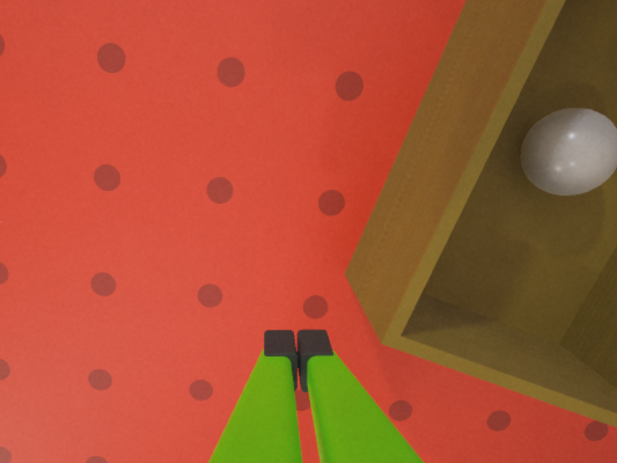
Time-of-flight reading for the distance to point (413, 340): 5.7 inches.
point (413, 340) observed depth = 5.7 inches.
